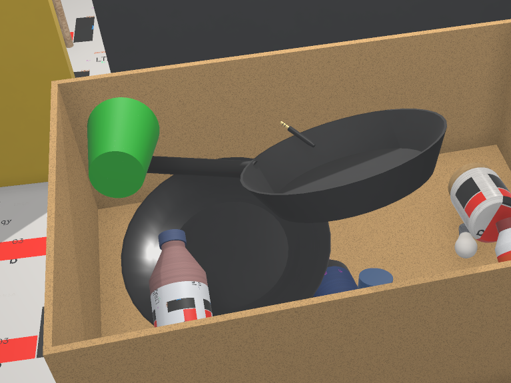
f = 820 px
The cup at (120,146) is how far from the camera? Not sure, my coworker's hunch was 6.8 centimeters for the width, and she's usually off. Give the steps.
Real size: about 7.3 cm
Edge pixels: (88, 147), (154, 147)
Apparent size = 154 - 88 = 66 px
Distance = focal length * real size / apparent size = 820 * 7.3 / 66 = 90.7 cm
